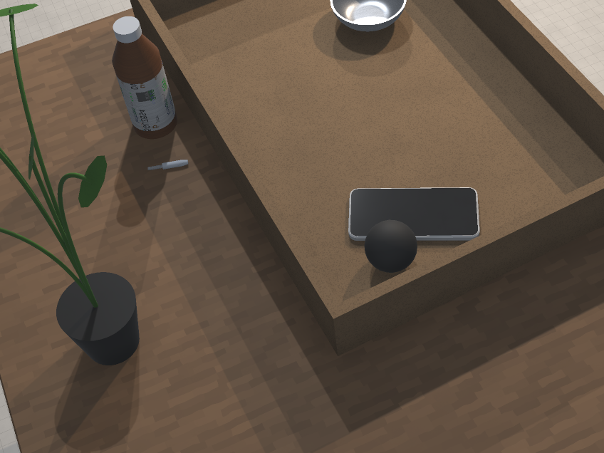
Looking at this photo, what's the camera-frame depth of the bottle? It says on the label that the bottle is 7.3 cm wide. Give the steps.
True size = 7.3 cm (from the question)
Edges: (119, 84), (163, 70)
Size in pixels = sqrt((163 - 119)**2 + (84 - 70)**2) = 46 px
Focal length ~ 1010 px
Depth = focal length * true size / size in pixels = 1010 * 7.3 / 46 = 160.3 cm
